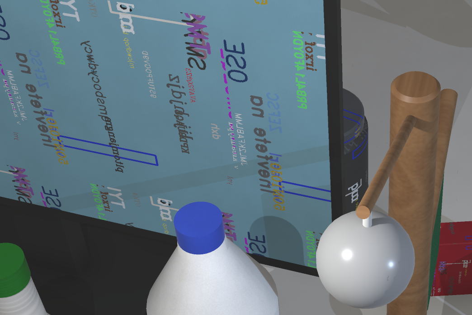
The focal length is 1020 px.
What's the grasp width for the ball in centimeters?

3.9

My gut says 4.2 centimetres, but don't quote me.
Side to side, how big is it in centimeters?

3.9

